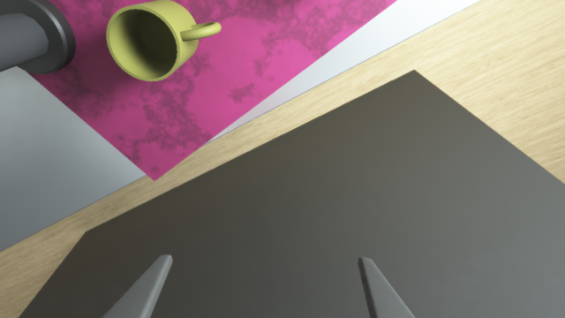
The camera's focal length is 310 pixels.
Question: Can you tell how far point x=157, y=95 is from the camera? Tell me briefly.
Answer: The camera depth at point x=157, y=95 is 41.7cm.

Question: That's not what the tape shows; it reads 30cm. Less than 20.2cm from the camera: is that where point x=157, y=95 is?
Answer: No.

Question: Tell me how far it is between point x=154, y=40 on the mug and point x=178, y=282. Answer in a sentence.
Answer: The straight-line distance between point x=154, y=40 on the mug and point x=178, y=282 is 45.6cm.

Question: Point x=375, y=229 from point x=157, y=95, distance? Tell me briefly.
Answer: The 3D distance between point x=375, y=229 and point x=157, y=95 comes to 32.9cm.

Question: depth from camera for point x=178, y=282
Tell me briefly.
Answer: Point x=178, y=282 is at a depth of 57.5cm.

